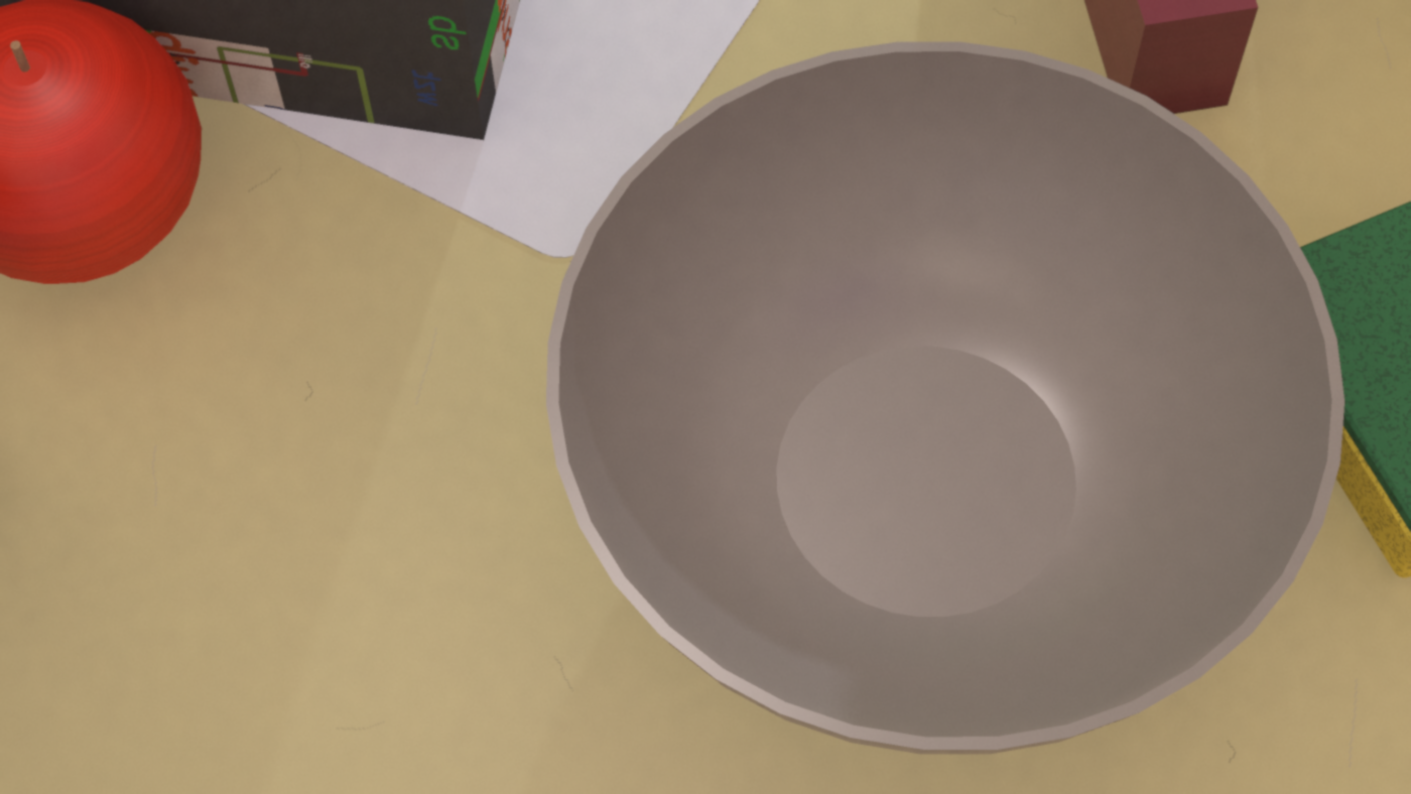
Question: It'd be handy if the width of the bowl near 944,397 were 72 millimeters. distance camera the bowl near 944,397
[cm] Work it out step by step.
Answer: Actual size ≈ 19.0 cm
Opposite edges: (546, 404), (1342, 391)
Size in pixels = √((1342 - 546)² + (404 - 391)²) = 796 px
Focal length ≈ 2610 px
Depth = focal length × actual size / size in pixels = 2610 × 19.0 / 796 = 62.3 cm
